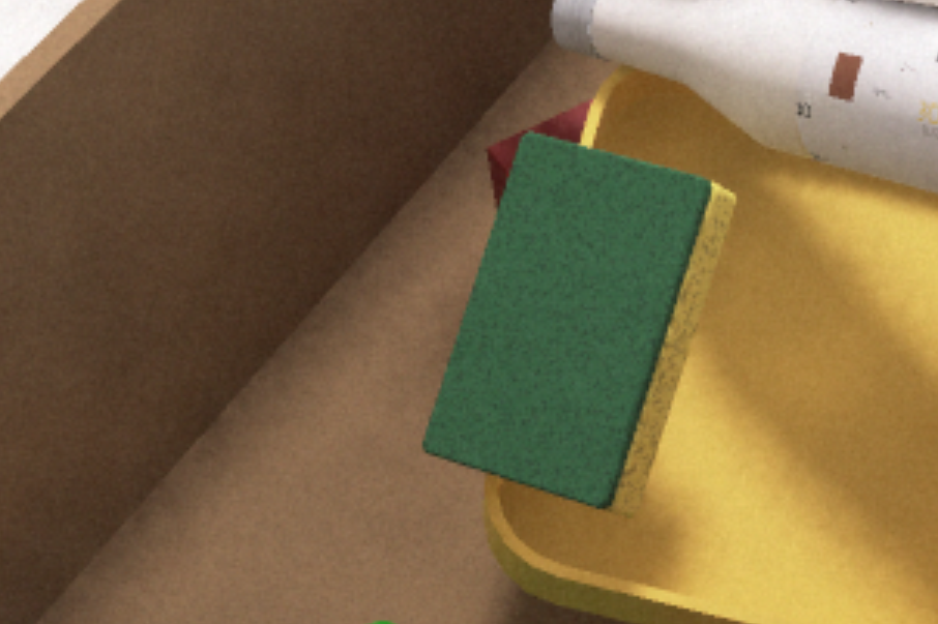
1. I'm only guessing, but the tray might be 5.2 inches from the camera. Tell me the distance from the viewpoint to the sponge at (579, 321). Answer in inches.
About 37.8 inches from the camera.
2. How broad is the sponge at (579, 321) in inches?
My estimate is 3 inches.
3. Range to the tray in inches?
About 41.1 inches.
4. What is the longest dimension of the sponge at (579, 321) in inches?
Roughly 4.3 inches at its longest.
